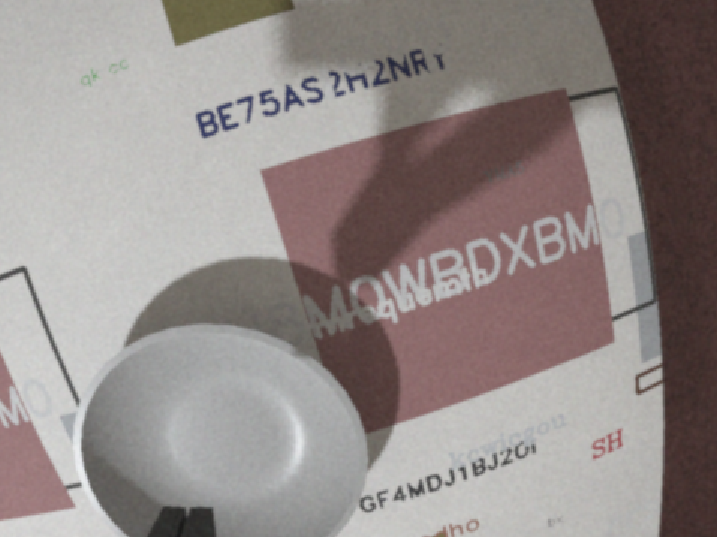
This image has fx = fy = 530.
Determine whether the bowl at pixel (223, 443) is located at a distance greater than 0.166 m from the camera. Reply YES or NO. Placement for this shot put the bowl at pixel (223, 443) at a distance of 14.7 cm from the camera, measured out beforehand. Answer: NO
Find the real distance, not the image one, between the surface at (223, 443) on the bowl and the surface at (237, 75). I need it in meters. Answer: 0.106 m
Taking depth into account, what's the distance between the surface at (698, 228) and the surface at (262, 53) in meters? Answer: 0.979 m
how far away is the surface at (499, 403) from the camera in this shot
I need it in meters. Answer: 0.161 m
